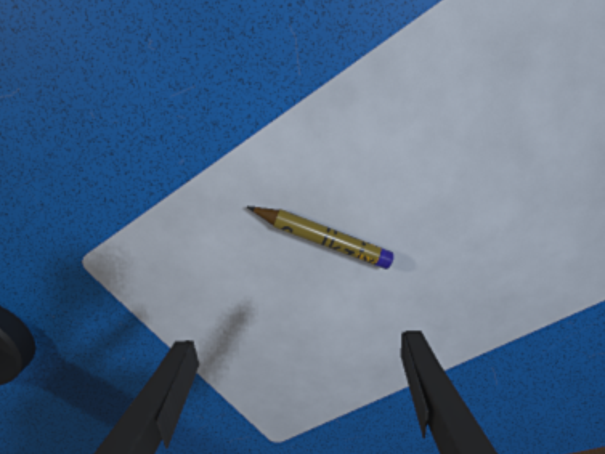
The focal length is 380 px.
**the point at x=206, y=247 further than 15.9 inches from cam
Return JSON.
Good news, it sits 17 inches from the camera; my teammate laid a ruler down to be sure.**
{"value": true}

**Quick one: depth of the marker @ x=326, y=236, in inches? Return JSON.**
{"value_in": 15.6}

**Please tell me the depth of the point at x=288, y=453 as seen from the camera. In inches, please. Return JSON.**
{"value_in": 22.7}

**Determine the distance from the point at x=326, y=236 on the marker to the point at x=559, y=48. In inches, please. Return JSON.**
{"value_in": 10.5}

